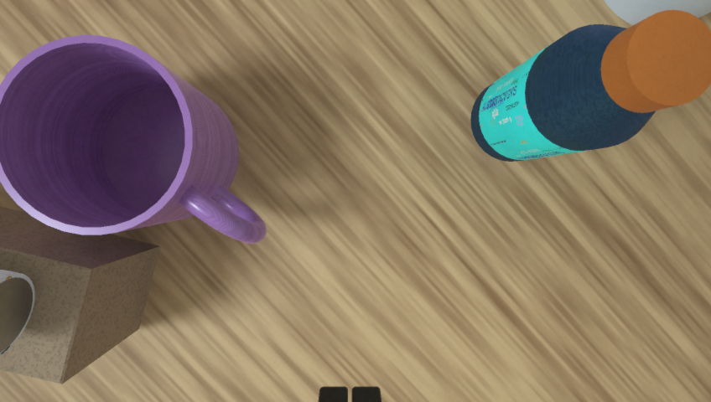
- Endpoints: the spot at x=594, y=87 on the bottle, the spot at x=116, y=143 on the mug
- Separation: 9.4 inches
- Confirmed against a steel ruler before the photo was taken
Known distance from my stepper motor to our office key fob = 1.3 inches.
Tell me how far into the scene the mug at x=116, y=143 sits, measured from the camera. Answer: about 9.5 inches
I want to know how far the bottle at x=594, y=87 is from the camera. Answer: about 5.9 inches
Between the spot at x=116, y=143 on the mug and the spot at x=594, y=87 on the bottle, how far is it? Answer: 9.4 inches
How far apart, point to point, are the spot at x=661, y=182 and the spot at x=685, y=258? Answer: about 2 inches
